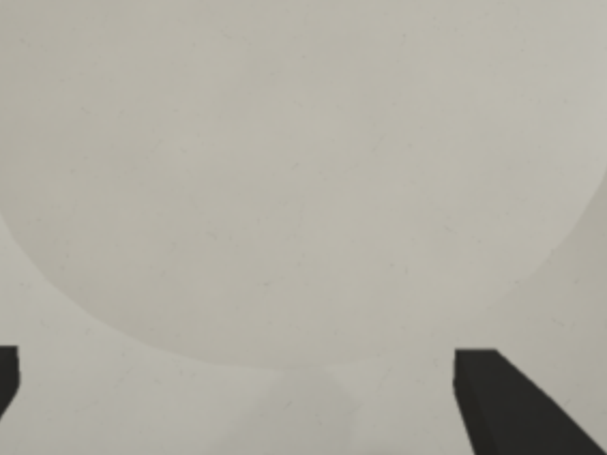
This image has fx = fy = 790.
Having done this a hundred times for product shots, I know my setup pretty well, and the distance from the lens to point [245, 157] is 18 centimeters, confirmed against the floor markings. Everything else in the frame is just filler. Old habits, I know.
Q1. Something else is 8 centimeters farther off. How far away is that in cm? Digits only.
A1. 26

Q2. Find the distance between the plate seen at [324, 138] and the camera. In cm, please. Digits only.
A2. 18

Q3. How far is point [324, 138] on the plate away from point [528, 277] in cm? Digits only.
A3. 5

